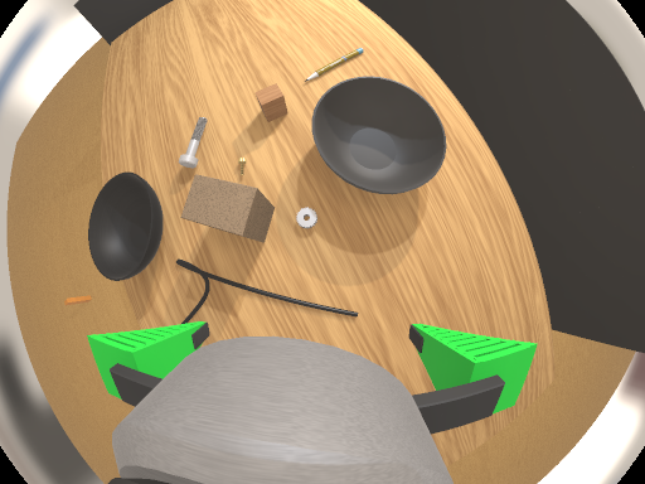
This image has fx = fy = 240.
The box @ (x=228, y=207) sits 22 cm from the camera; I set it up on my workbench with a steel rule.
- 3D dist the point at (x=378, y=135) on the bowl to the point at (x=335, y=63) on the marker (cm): 16
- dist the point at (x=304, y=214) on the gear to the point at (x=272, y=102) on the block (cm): 16
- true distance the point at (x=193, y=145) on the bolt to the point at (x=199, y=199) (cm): 14
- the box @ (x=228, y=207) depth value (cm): 22
